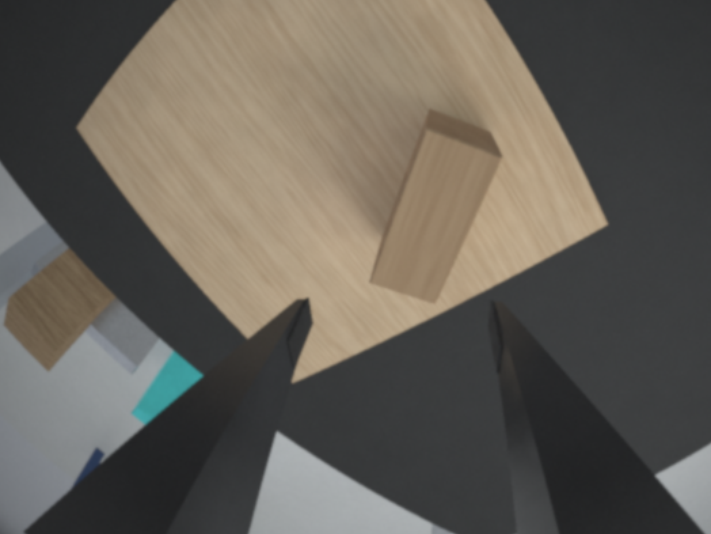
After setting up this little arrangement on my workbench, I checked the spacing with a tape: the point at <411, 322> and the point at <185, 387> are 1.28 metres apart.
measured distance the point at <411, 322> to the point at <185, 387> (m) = 1.28
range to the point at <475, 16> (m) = 0.18
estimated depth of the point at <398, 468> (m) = 0.38
